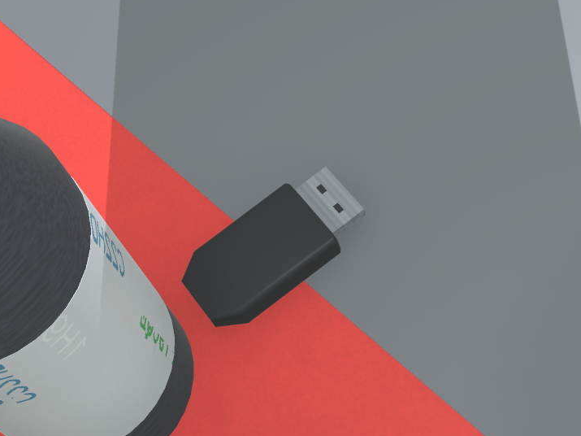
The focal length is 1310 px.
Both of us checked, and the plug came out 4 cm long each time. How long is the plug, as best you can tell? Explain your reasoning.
True span = 4.0 cm, as given
Answer: 4.0 cm
